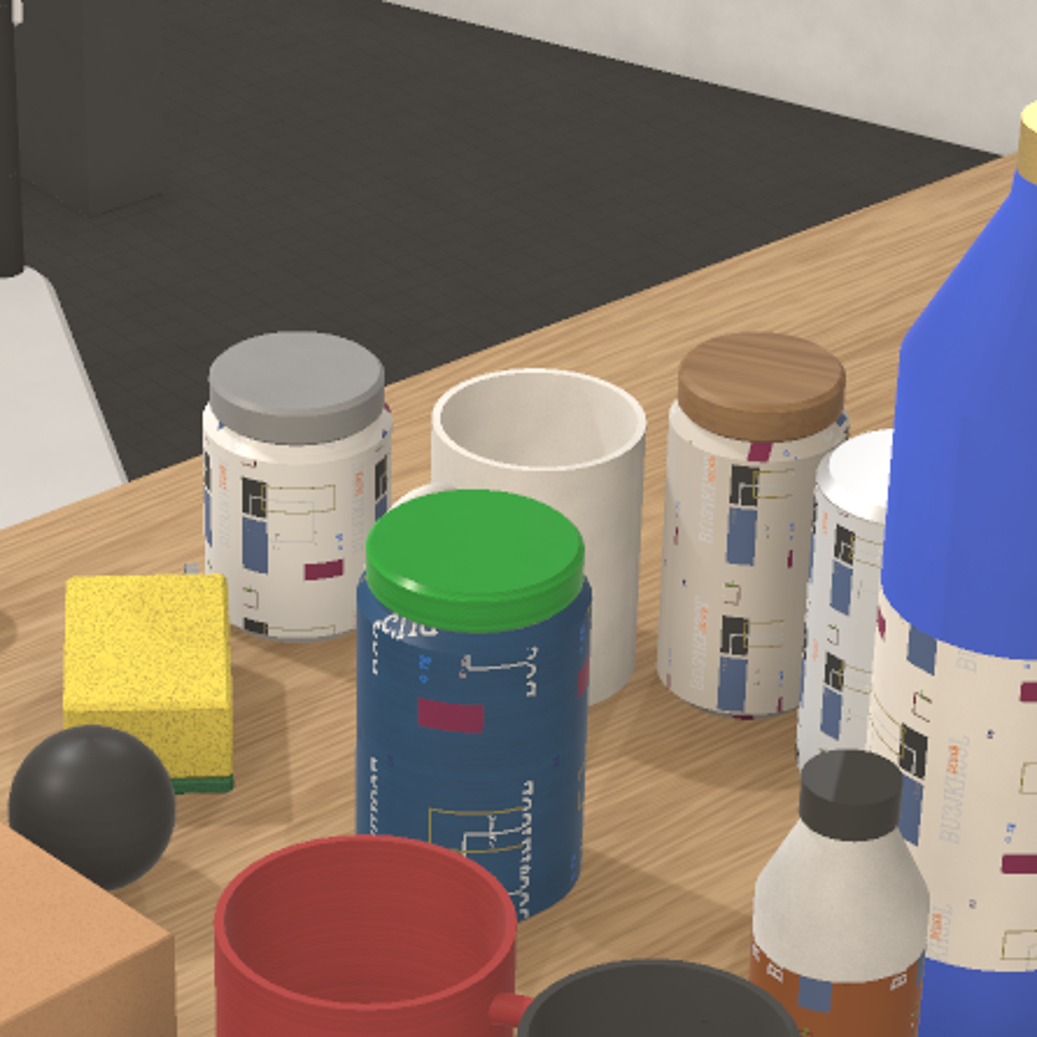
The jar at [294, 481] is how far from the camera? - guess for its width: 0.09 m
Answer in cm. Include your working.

Actual span ≈ 6.8 cm
Endpoints: (203, 487), (390, 487)
Span in pixels = 390 - 203 = 187 px
Focal length ≈ 4180 px
Depth = focal length * actual span / span in pixels = 4180 * 6.8 / 187 = 152.0 cm
